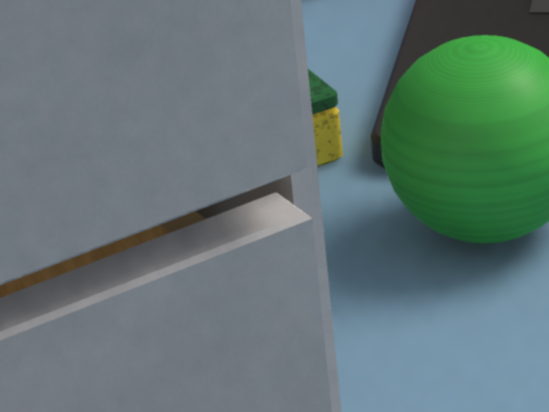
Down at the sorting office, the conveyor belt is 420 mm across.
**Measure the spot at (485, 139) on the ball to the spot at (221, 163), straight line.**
365 mm

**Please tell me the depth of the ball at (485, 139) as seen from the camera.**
819 mm

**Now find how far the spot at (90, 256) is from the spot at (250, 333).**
81 mm

